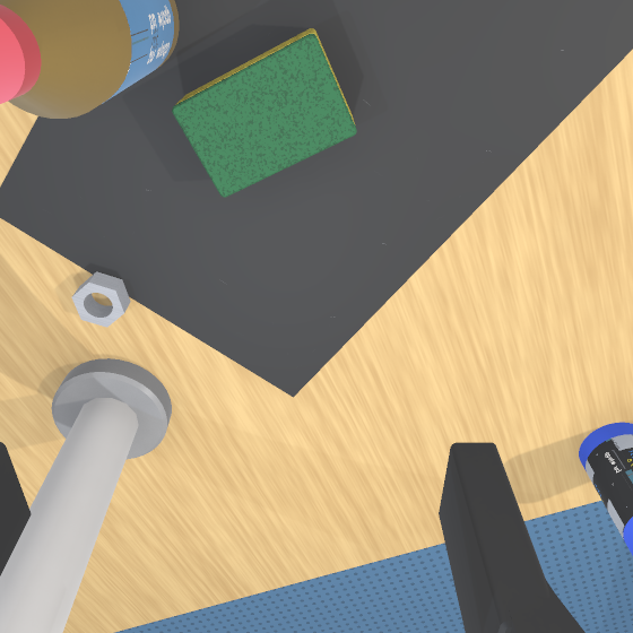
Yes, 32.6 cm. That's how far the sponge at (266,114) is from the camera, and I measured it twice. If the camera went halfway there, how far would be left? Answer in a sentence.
That comes to 16.3 cm.
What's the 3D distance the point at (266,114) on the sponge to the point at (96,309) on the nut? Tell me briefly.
Straight line: 19.5 cm.
